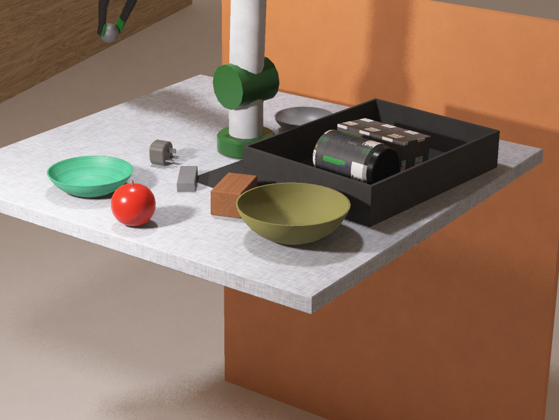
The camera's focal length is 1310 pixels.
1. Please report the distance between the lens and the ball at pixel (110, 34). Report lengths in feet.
9.3
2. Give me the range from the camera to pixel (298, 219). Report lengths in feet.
7.4
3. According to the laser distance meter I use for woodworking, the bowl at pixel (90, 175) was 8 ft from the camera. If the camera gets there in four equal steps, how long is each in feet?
2
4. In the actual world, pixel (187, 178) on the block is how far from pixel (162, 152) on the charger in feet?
0.4
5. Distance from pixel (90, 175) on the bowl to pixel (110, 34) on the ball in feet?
1.6
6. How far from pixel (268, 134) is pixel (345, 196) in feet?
1.3
